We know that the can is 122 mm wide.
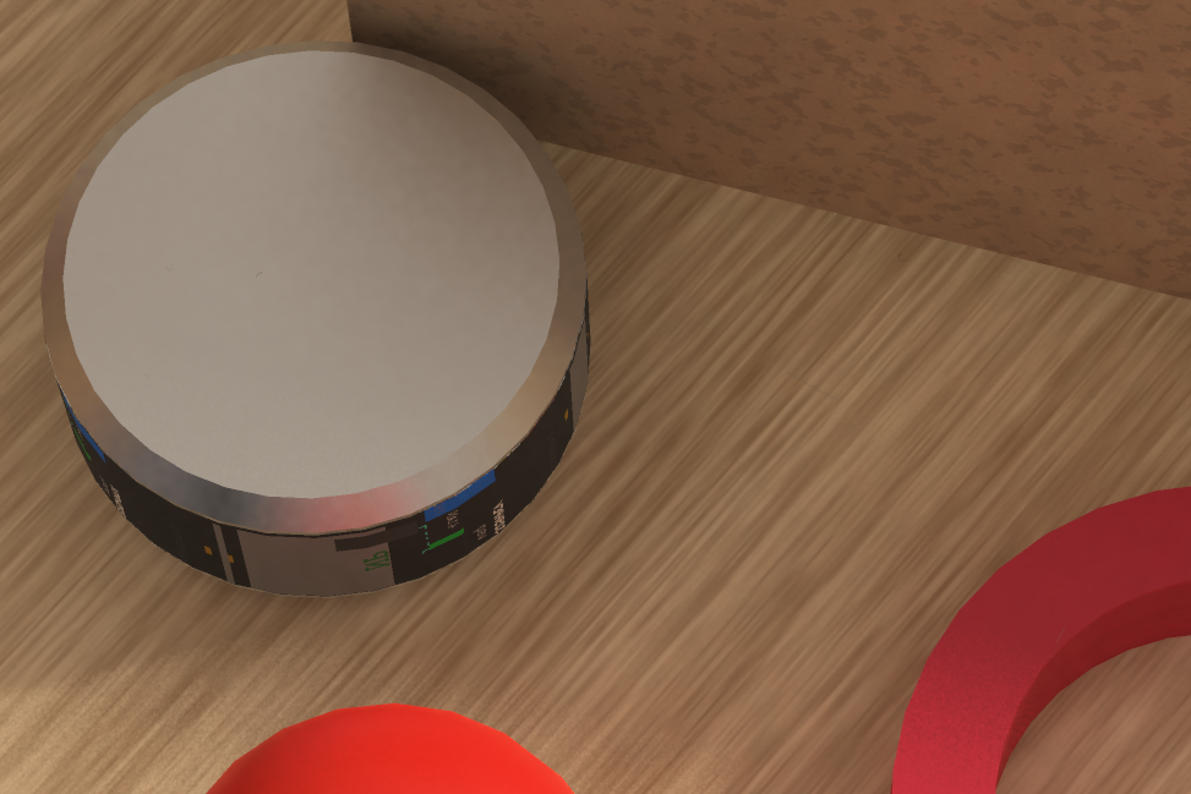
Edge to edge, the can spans 122 mm.
